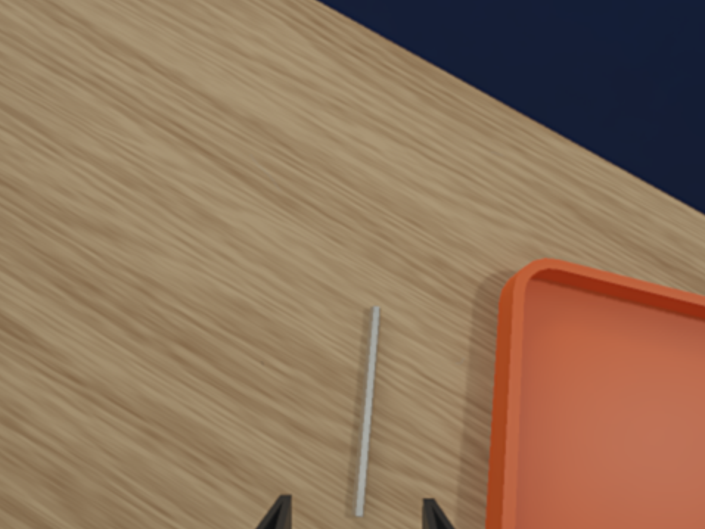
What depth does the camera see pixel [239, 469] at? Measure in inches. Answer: 7.7 inches
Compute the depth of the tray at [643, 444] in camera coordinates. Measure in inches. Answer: 8.8 inches
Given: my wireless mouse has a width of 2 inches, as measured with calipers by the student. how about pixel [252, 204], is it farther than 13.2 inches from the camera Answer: no
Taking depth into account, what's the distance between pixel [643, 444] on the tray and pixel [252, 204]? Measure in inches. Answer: 7 inches
